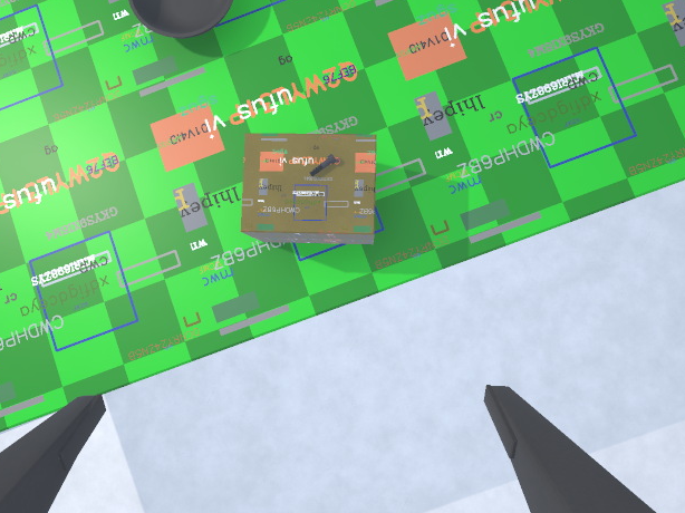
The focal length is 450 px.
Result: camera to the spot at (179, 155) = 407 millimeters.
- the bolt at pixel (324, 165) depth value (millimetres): 319
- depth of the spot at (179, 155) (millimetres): 407
